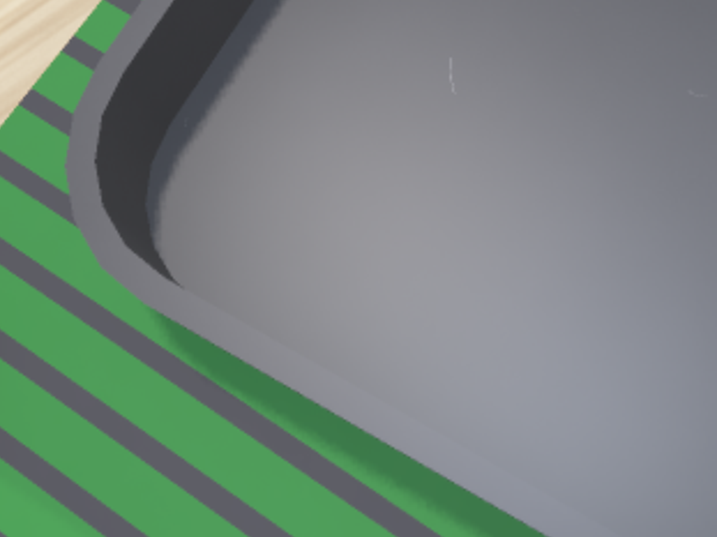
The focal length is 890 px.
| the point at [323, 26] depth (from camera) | 18 cm. |
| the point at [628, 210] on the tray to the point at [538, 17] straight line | 4 cm. |
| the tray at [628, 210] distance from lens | 16 cm. |
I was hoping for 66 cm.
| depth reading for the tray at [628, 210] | 16 cm. |
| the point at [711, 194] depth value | 16 cm. |
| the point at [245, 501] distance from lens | 16 cm. |
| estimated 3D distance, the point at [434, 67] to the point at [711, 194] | 6 cm. |
